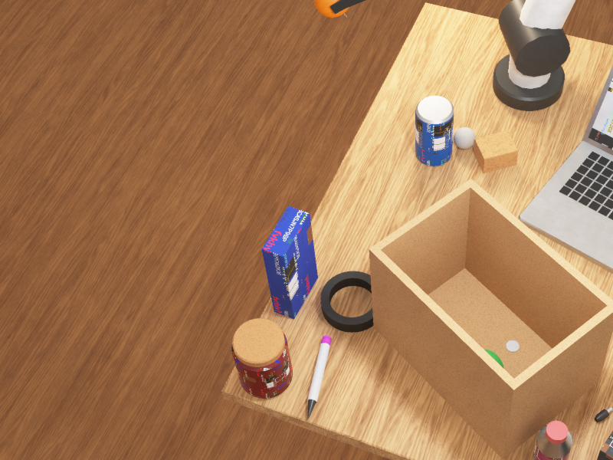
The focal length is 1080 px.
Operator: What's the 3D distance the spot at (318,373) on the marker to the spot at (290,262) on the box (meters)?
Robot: 0.18
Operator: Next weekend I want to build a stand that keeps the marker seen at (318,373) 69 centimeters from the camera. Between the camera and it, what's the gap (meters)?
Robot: 1.69
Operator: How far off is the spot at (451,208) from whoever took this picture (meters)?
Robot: 1.63
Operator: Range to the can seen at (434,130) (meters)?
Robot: 1.85
